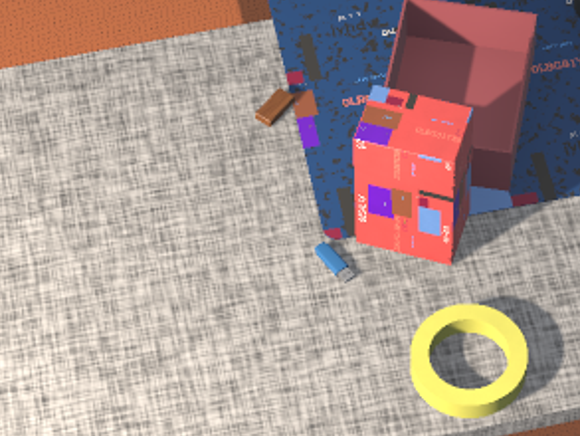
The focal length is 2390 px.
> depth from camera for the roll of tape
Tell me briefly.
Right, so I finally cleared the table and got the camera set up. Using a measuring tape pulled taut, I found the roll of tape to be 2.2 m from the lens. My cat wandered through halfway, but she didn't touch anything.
That's 2.2 m.
